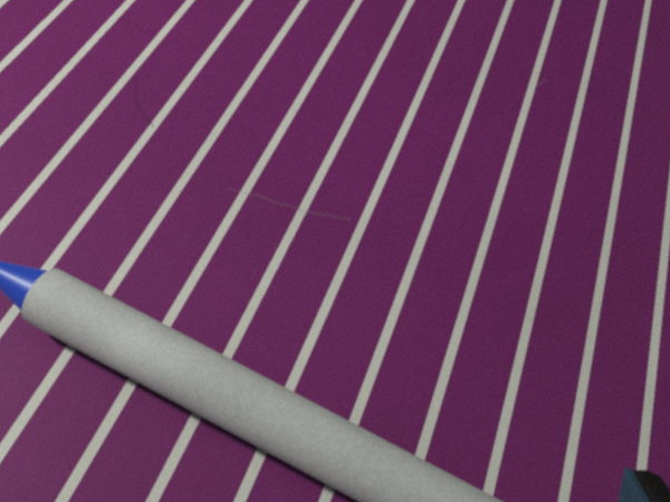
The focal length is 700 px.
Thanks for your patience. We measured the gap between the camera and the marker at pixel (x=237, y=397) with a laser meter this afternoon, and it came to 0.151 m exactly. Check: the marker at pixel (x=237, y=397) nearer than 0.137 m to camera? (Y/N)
N
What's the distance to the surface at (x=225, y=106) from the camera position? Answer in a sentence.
The depth is 0.216 m.
